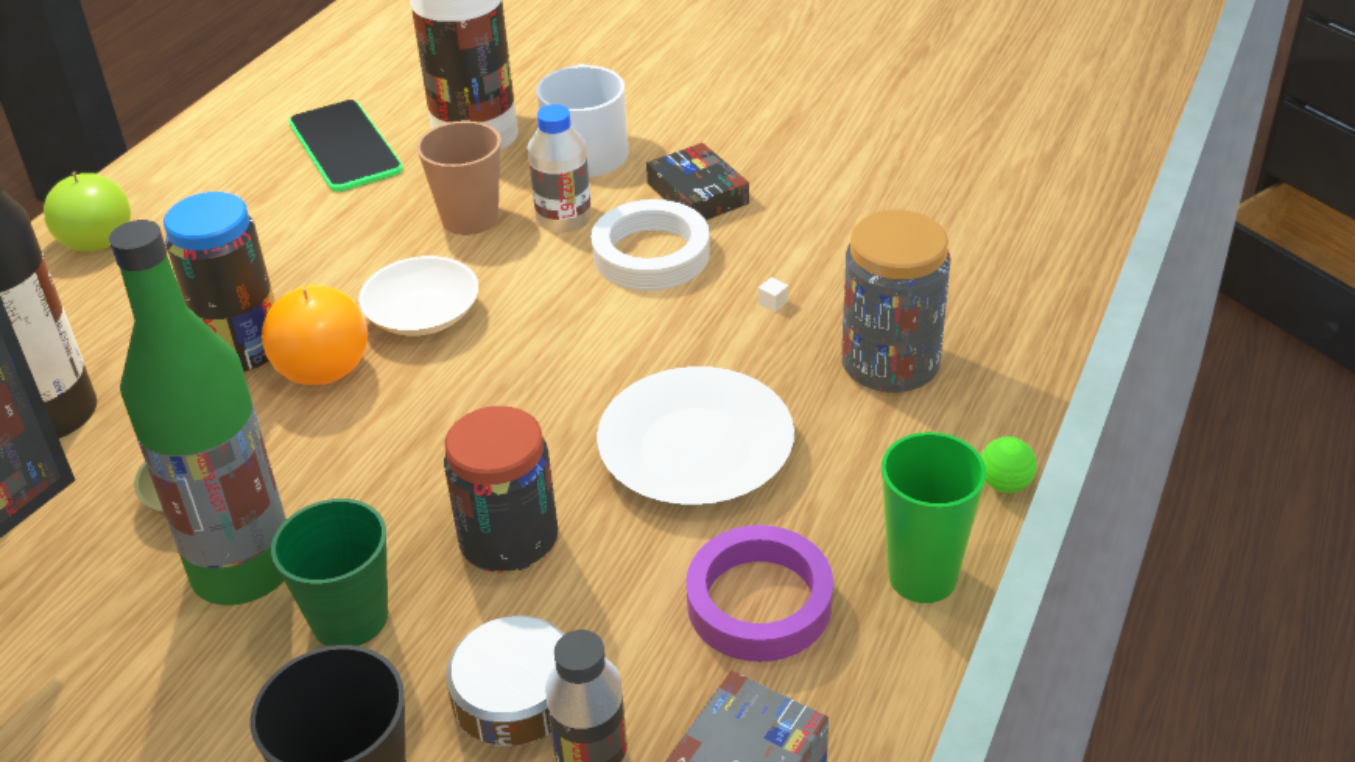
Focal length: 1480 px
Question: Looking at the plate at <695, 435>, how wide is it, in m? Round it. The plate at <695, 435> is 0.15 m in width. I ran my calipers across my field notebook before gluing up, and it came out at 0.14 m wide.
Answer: 0.15 m

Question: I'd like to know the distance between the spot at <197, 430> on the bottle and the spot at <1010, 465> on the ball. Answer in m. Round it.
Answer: 0.56 m

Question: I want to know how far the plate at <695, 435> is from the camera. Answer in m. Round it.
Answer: 1.16 m

